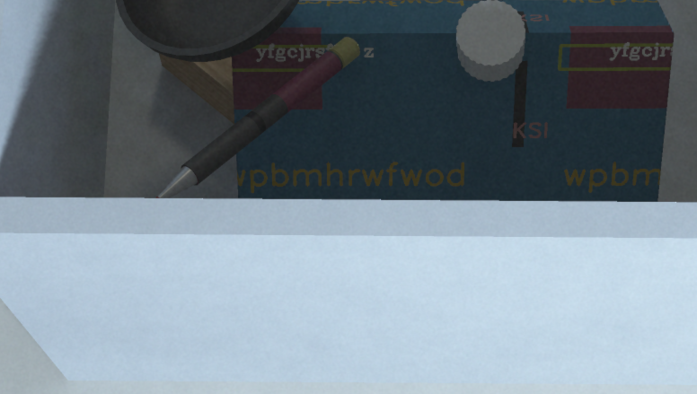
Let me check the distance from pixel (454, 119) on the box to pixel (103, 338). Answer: 17 centimetres
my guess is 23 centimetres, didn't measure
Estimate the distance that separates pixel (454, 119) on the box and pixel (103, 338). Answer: 17 centimetres
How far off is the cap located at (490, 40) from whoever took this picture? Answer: 56 centimetres
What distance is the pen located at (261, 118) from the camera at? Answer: 56 centimetres
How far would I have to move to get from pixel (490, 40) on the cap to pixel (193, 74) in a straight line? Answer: 16 centimetres
